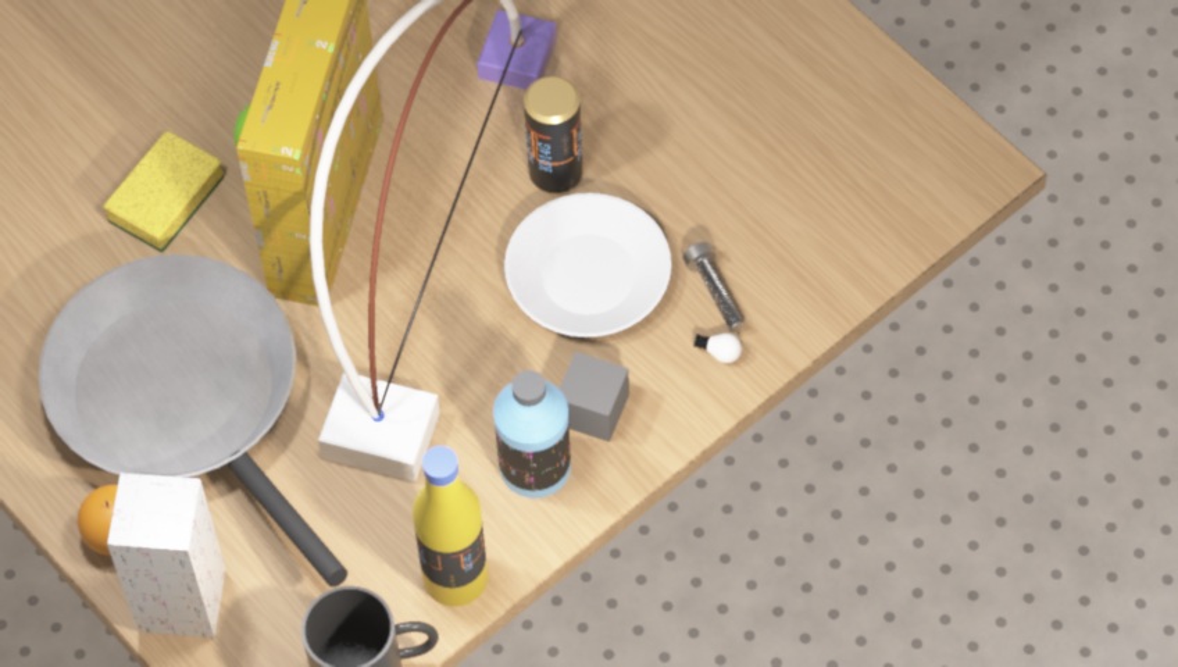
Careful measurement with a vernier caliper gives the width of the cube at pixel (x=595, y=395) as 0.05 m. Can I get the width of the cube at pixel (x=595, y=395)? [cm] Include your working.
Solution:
True size = 5.0 cm (from the question)
No estimate is needed, so the answer is 5.0 cm.
